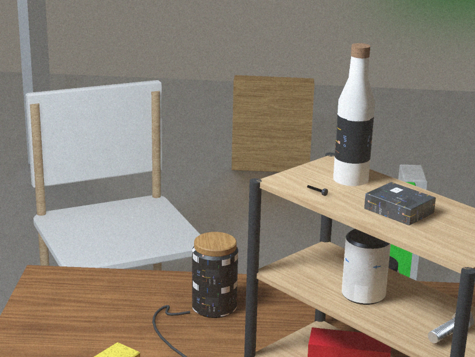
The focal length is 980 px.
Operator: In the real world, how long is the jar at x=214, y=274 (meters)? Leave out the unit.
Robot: 0.17
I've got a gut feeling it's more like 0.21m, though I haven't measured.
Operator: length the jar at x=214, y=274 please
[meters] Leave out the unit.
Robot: 0.17
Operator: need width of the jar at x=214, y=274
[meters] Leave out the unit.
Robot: 0.09
